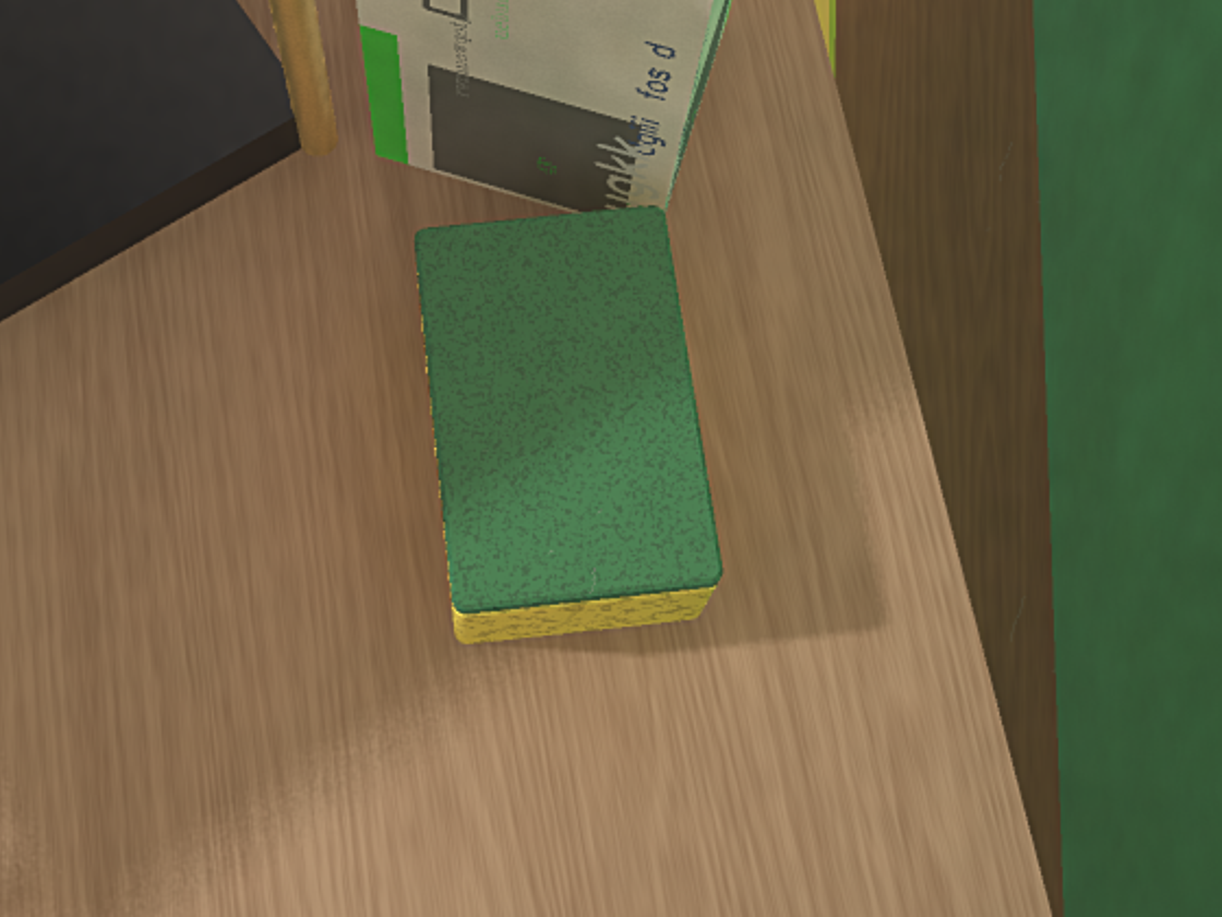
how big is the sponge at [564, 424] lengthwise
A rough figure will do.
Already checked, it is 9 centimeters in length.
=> 9 centimeters.
